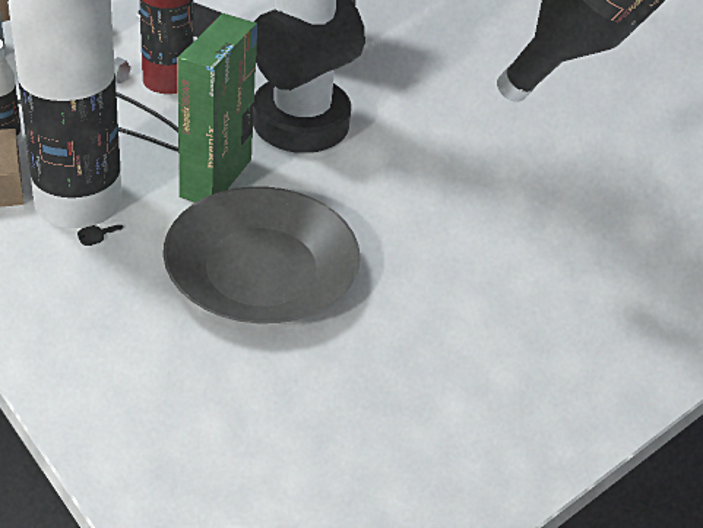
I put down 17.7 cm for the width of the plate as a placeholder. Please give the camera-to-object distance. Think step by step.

True size: about 18.4 cm
Opposite edges: (164, 255), (358, 255)
Apparent size = 358 - 164 = 194 px
Focal length: about 1050 px
Depth = focal length * true size / apparent size = 1050 * 18.4 / 194 = 99.6 cm
